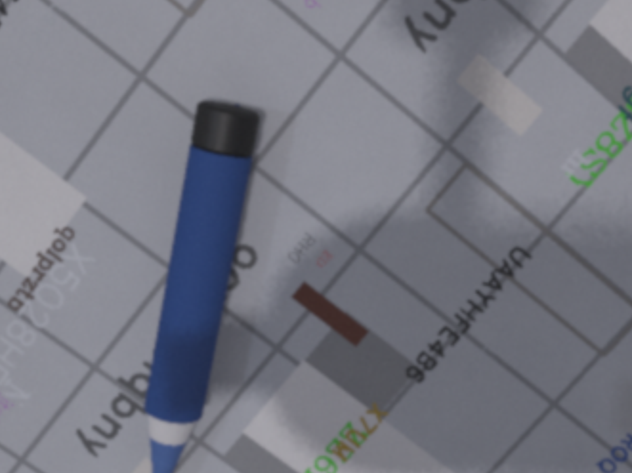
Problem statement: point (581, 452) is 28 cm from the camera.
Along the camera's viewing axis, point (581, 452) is 28 cm out.
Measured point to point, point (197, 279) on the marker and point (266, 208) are 2.9 cm apart.
